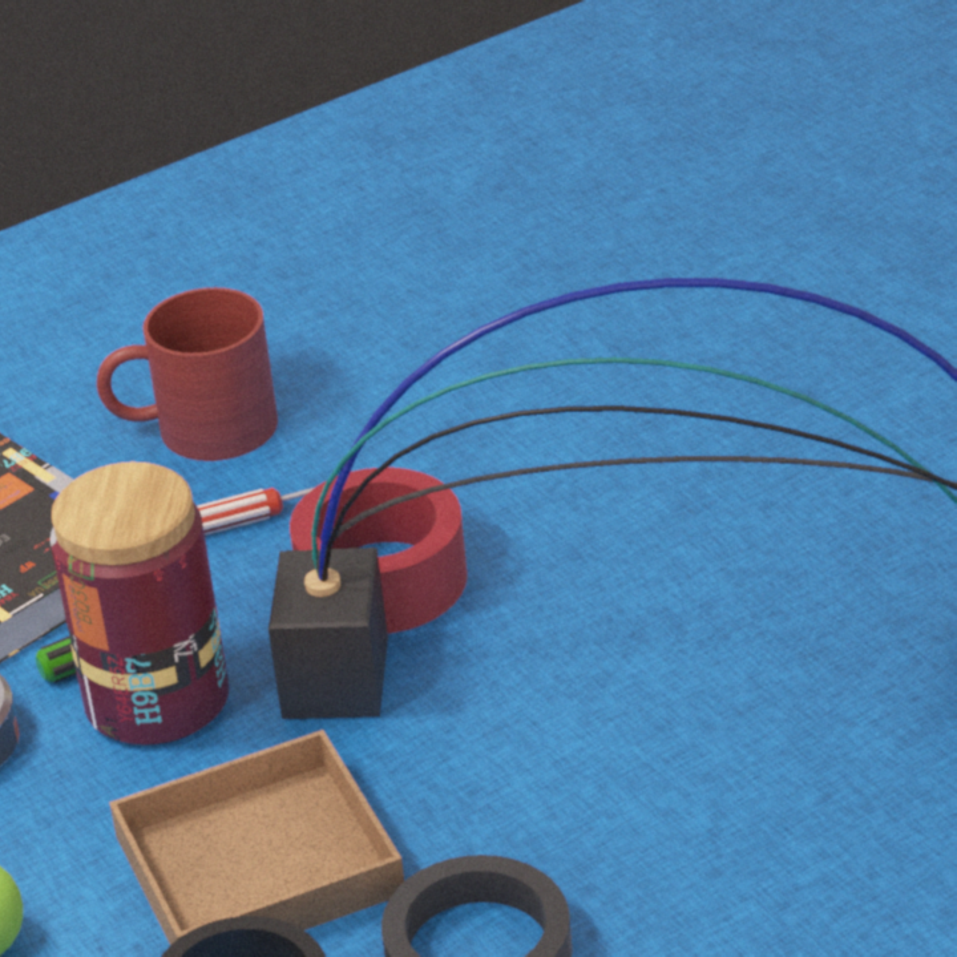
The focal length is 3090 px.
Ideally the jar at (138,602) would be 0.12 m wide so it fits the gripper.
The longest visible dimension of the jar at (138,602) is 0.17 m.
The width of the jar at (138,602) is 0.09 m.
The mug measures 0.12 m across.
